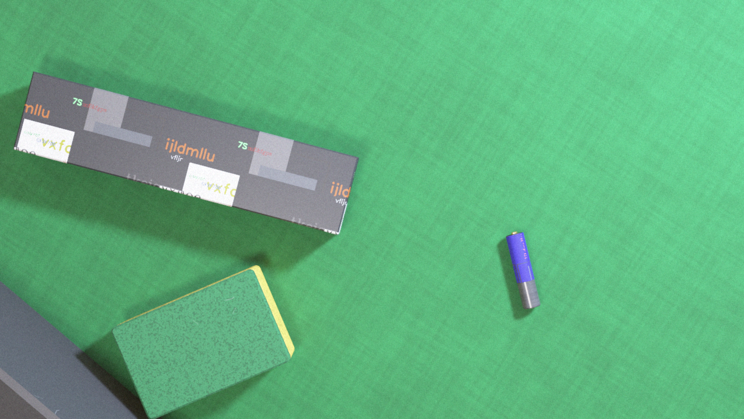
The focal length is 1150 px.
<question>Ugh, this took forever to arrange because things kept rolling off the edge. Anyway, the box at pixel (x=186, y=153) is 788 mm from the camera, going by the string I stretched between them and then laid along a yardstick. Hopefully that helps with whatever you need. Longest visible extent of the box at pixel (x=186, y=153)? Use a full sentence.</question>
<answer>The overall length of the box at pixel (x=186, y=153) works out to 231 mm.</answer>
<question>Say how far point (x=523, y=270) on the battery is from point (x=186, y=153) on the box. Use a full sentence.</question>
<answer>Between point (x=523, y=270) on the battery and point (x=186, y=153) on the box, the distance is 251 mm.</answer>
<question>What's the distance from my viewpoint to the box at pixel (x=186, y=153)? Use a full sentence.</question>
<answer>The box at pixel (x=186, y=153) sits 788 mm from the camera.</answer>
